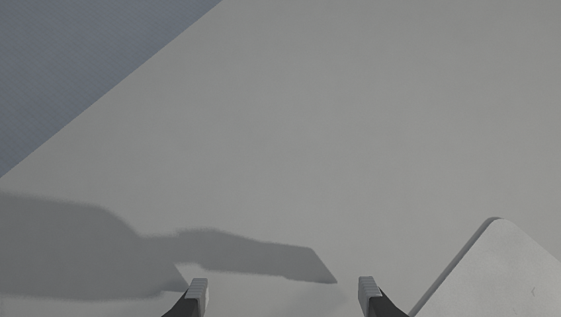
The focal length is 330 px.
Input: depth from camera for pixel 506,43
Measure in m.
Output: approximately 0.261 m
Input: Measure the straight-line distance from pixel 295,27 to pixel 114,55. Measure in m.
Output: approximately 1.312 m
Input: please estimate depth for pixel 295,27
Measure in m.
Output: approximately 0.26 m
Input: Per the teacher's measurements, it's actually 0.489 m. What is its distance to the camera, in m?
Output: 0.489 m
